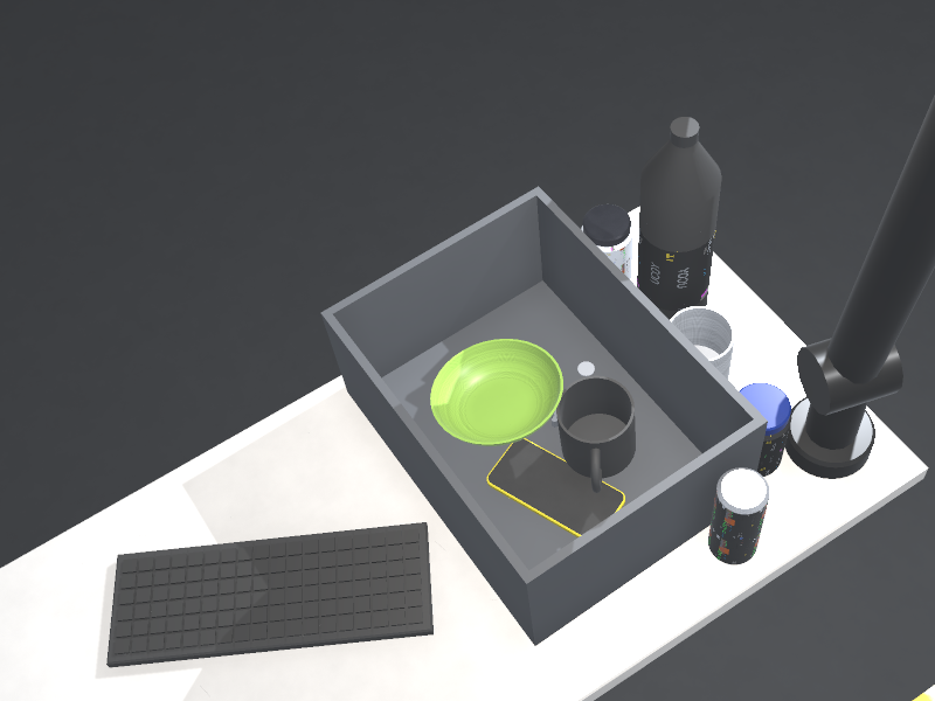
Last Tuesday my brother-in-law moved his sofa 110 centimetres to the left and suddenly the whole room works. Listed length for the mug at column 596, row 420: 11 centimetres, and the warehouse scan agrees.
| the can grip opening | 4 centimetres |
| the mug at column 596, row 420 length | 11 centimetres |
